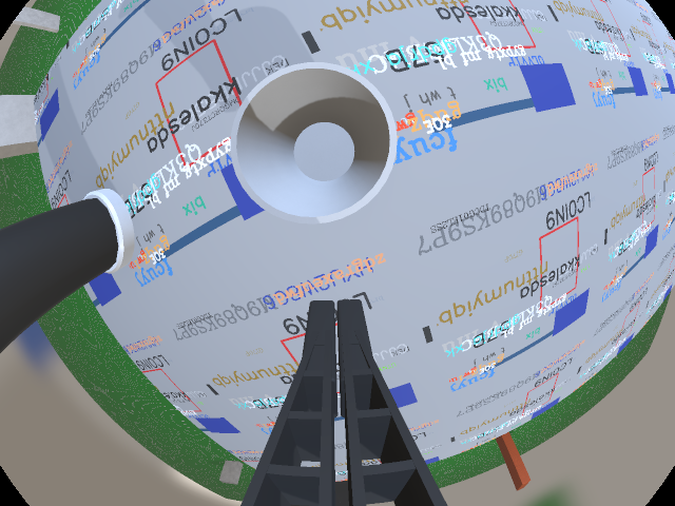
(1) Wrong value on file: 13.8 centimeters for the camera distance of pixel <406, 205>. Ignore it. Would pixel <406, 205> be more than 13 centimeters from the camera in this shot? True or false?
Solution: True
